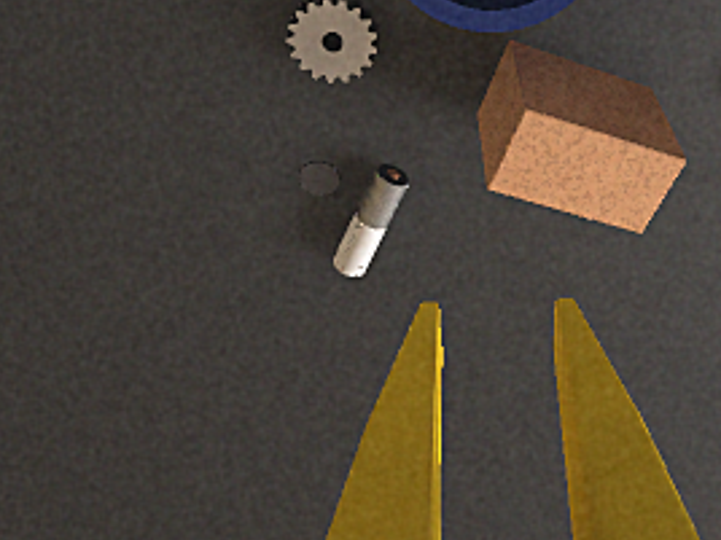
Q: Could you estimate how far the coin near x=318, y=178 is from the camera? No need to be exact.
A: 17 inches.
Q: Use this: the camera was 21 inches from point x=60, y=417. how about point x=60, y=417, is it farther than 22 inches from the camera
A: No.
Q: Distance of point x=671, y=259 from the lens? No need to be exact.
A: 17 inches.
